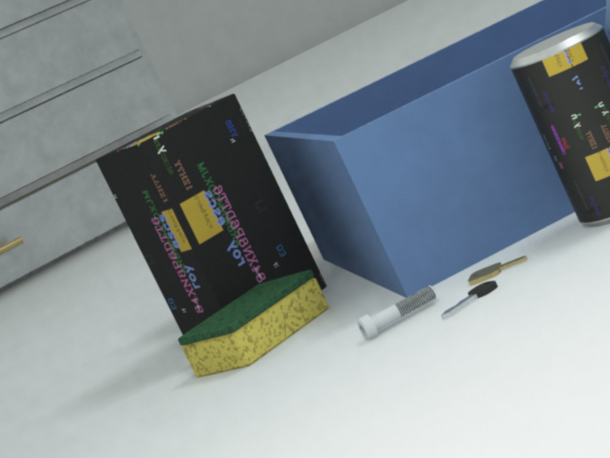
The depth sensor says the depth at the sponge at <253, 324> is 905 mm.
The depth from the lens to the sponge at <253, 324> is 905 mm.
